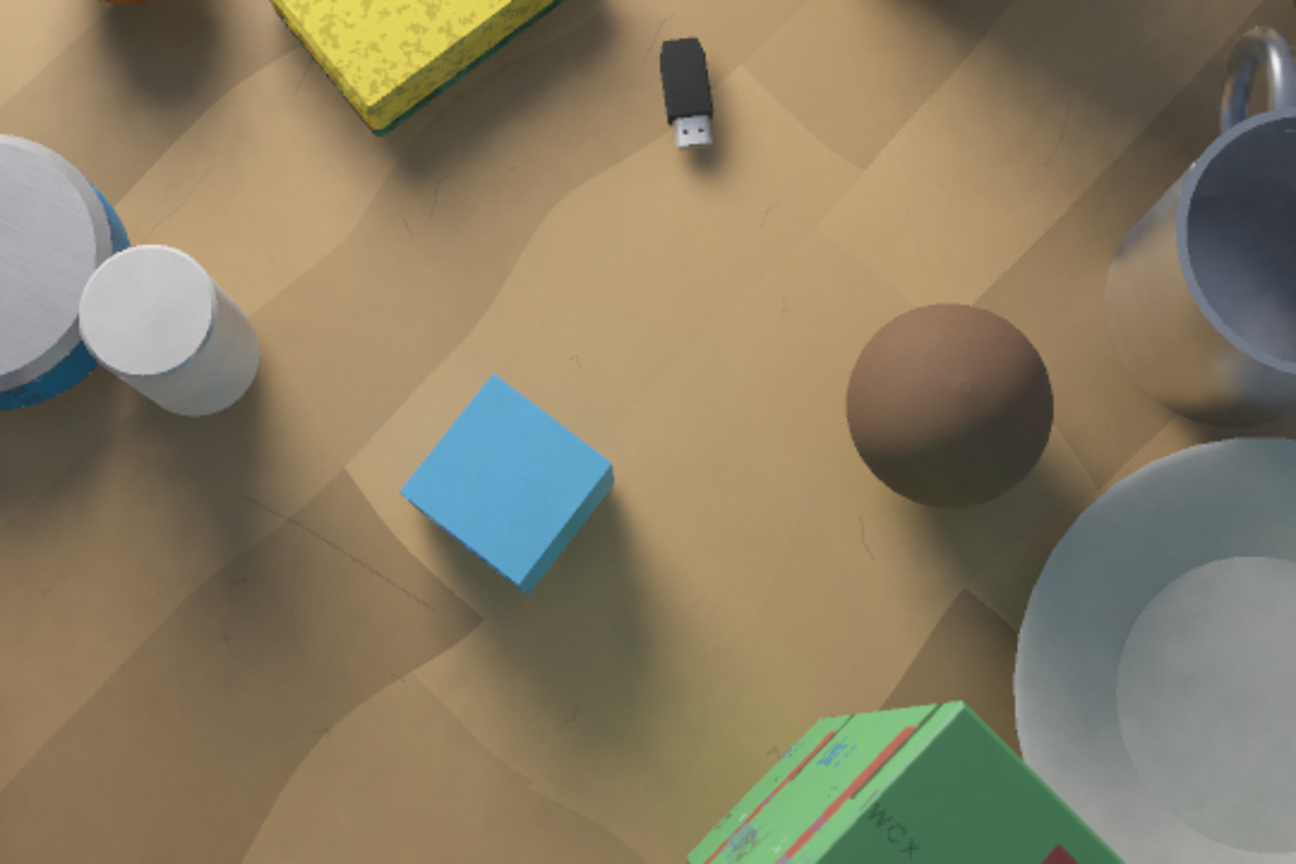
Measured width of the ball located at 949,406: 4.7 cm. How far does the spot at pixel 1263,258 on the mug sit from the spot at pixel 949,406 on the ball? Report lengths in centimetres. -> 11
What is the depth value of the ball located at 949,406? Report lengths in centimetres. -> 43.5
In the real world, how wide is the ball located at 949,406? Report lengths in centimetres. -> 4.7
